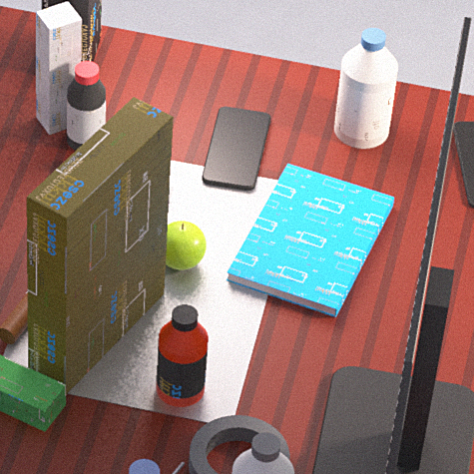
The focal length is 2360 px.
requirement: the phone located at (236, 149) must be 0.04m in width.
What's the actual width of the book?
0.14m
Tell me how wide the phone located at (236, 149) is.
0.07m
